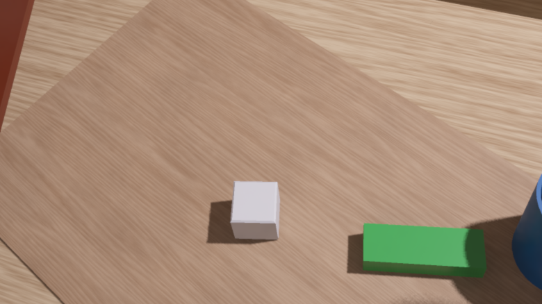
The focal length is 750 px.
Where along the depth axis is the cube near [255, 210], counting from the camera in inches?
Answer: 25 inches
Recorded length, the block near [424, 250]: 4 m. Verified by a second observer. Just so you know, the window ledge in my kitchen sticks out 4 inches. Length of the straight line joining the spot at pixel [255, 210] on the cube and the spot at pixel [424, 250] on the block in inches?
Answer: 6 inches
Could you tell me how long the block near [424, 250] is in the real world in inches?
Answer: It looks closer to 4 inches, so I'd double-check that 4 m.
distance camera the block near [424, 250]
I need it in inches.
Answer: 24 inches
